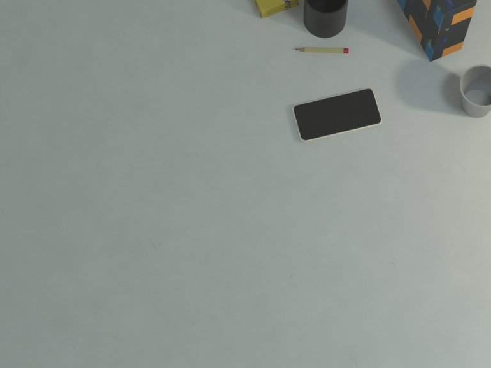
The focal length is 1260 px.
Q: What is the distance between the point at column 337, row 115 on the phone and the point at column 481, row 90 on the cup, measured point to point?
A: about 0.27 m
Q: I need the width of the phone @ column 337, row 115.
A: about 0.07 m
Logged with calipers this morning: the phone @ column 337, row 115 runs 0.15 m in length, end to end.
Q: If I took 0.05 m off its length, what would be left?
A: 0.1 m
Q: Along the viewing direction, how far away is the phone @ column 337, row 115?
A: about 2.23 m
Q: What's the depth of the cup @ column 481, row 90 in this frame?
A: about 2.25 m
